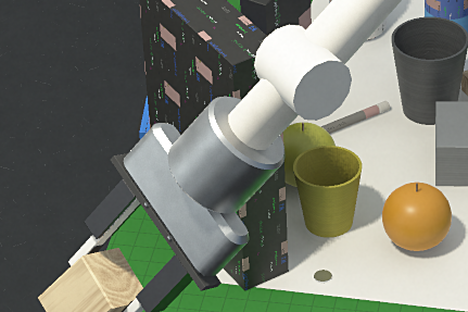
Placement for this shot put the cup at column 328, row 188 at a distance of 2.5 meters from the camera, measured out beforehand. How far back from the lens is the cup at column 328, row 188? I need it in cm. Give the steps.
Depth = 250.0 cm, as given
Answer: 250.0 cm
